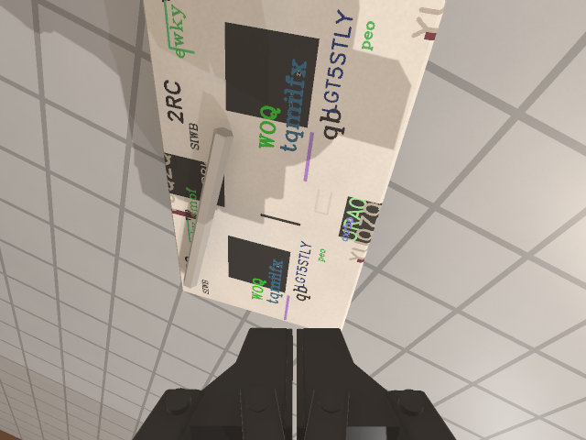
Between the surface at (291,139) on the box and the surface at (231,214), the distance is 3.4 cm.
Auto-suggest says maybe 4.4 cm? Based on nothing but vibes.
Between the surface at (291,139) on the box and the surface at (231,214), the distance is 3.4 cm.
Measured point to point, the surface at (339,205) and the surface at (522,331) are 11.1 cm apart.
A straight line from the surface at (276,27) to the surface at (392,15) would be 2.4 cm long.
